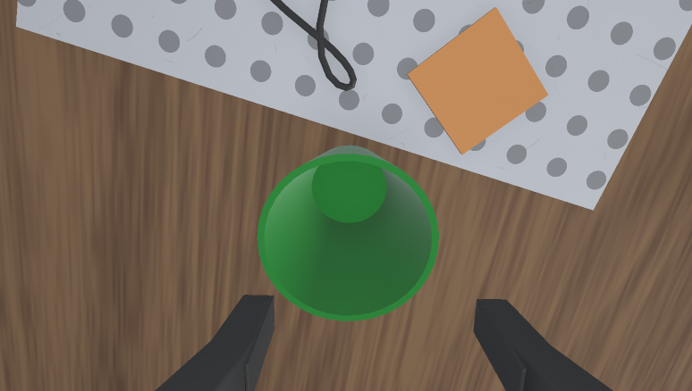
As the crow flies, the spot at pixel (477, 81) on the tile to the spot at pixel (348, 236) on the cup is 12.1 cm.
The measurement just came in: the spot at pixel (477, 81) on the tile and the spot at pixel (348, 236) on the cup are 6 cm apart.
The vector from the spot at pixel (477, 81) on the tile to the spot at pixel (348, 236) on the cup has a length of 6 cm.
